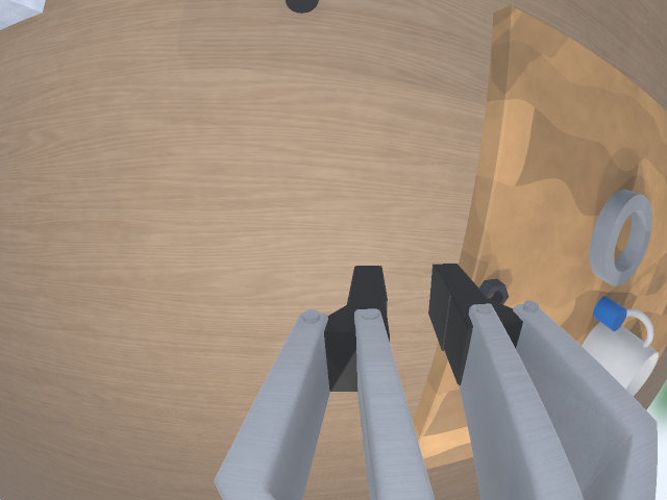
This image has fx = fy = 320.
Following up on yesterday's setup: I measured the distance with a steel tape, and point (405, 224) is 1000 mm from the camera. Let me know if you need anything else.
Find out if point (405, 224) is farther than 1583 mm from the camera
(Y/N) N
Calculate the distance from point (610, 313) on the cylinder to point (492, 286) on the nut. Approximately 226 mm
